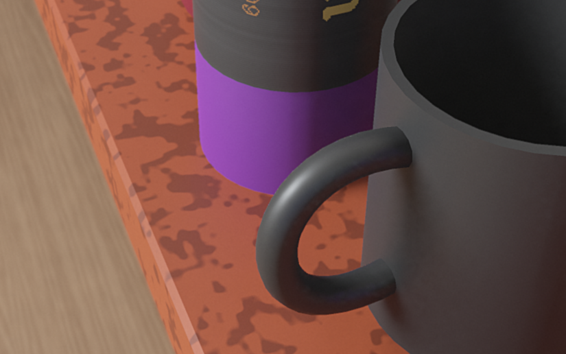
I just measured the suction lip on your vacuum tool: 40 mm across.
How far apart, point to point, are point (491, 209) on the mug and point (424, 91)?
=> The distance is about 64 mm.
